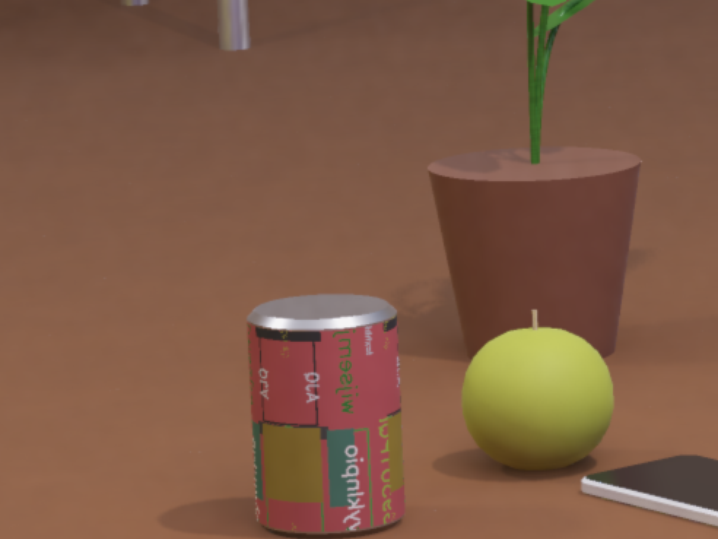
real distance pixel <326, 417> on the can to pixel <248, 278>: 0.7 m
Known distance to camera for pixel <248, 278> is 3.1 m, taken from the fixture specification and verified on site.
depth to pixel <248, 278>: 3.1 m
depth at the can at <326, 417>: 2.3 m
